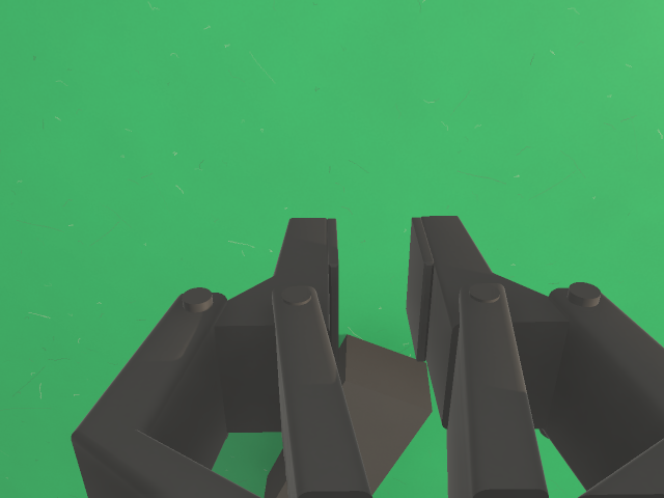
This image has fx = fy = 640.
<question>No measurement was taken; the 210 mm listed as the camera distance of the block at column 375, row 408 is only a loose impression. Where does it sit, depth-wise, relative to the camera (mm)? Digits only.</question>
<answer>229</answer>
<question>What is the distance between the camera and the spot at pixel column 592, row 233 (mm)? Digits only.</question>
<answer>218</answer>
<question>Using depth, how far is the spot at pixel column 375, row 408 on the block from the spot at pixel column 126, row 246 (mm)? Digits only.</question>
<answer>106</answer>
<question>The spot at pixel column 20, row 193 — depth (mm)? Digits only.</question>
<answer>219</answer>
